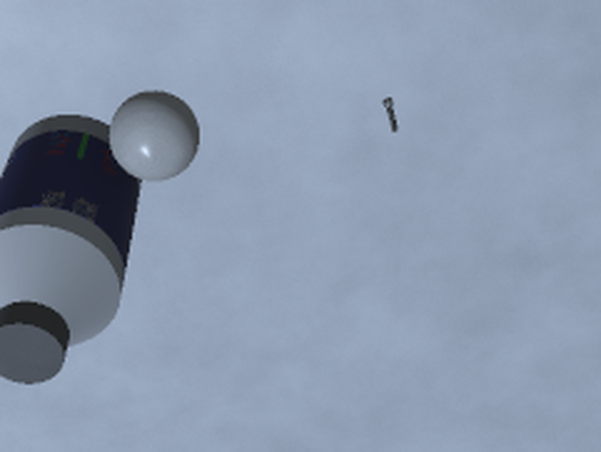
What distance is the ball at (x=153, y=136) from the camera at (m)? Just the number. 0.413
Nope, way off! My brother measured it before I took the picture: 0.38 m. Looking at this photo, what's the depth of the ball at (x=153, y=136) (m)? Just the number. 0.38
